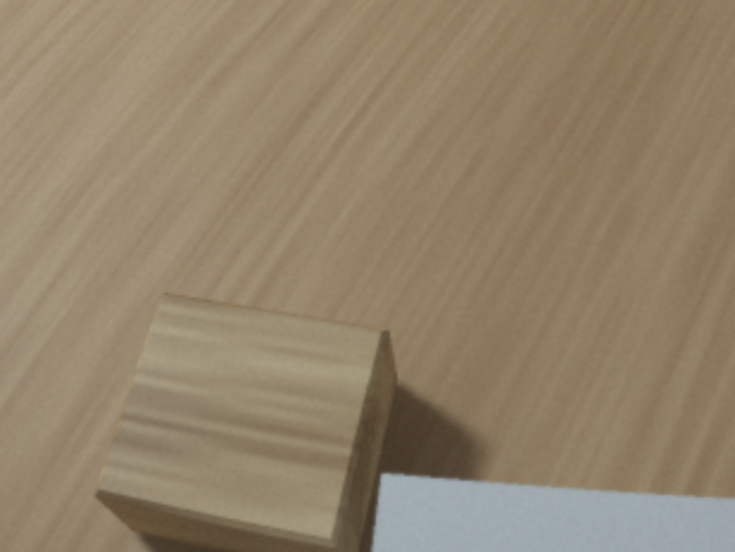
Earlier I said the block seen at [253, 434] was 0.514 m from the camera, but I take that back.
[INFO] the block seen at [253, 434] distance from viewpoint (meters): 0.17
